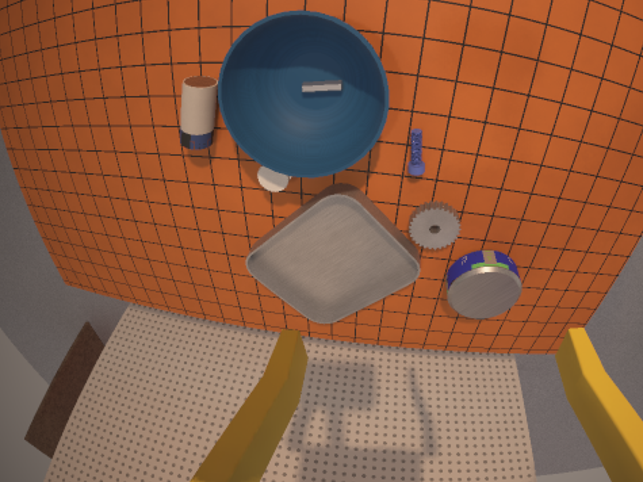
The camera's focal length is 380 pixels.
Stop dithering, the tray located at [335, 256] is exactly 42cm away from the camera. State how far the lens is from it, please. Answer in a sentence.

The z-distance from the camera to the tray located at [335, 256] is 42cm.

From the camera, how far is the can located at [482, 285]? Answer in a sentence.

The can located at [482, 285] has a depth from the camera of 36.6cm.

